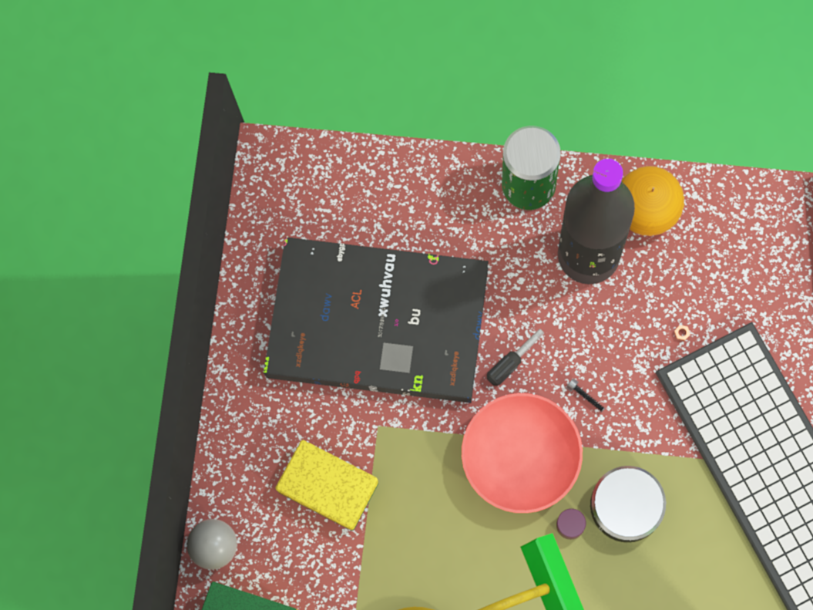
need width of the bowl Approx. 0.14 m.
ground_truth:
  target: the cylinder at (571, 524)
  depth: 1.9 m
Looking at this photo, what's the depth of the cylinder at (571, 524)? 1.9 m.
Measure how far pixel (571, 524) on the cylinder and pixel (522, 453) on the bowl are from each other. Approx. 0.1 m.
